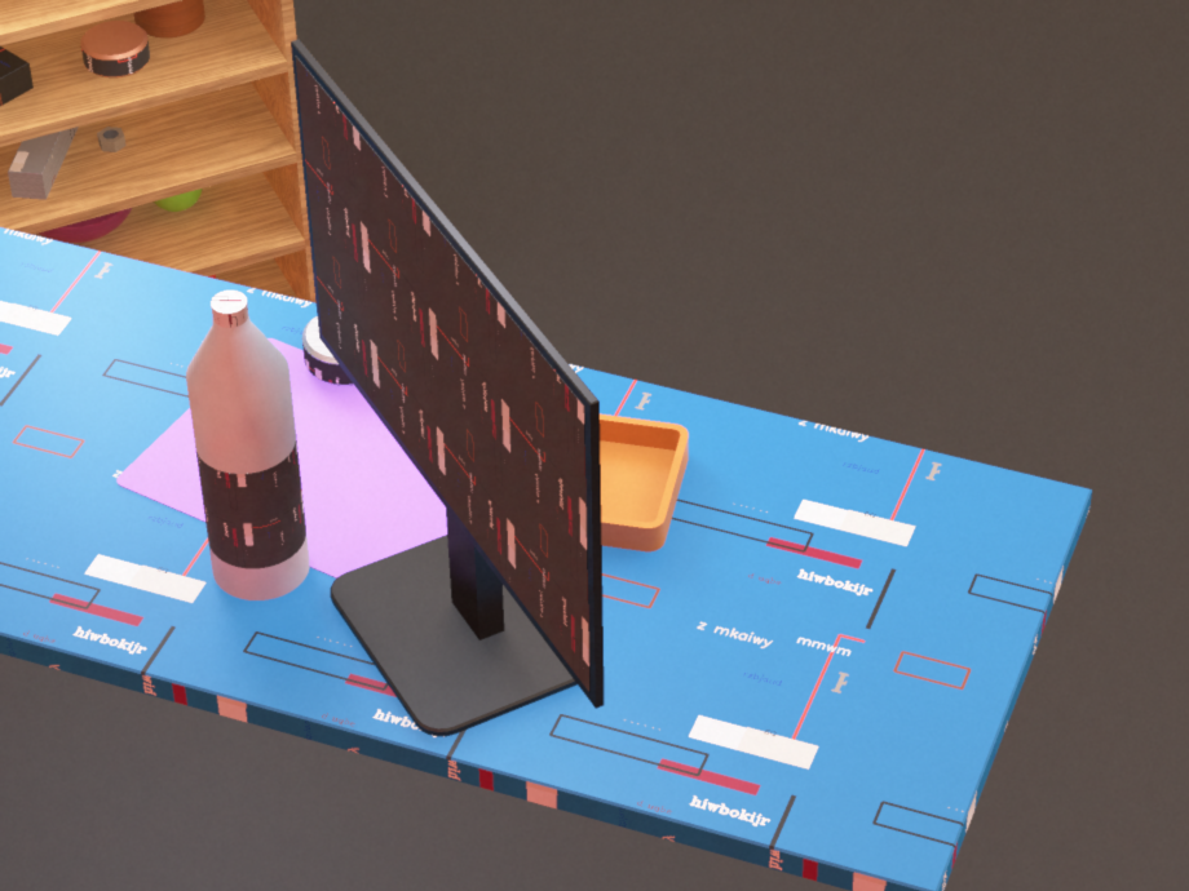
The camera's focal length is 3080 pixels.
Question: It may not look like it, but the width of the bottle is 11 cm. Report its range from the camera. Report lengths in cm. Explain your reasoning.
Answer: True size = 11.0 cm, as given
Edge pixels: (196, 450), (297, 439)
Apparent size = √((297 - 196)² + (450 - 439)²) = 102 px
Depth = focal length · true size / apparent size = 3080 · 11.0 / 102 = 332.2 cm
